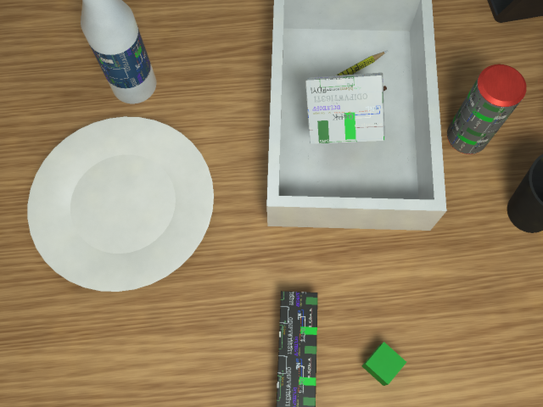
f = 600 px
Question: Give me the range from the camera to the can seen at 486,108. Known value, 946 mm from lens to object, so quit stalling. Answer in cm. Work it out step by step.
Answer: Distance = 94.6 cm (your figure)
No estimate is needed, so the answer is 94.6 cm.
